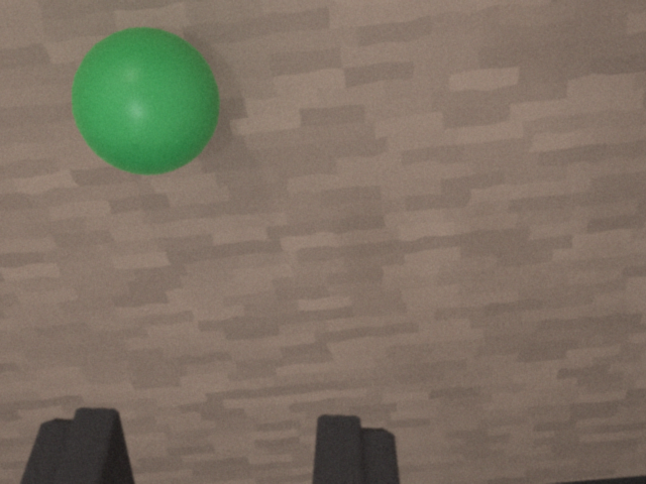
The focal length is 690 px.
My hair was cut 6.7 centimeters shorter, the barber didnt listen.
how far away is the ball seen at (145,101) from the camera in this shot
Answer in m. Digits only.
0.242
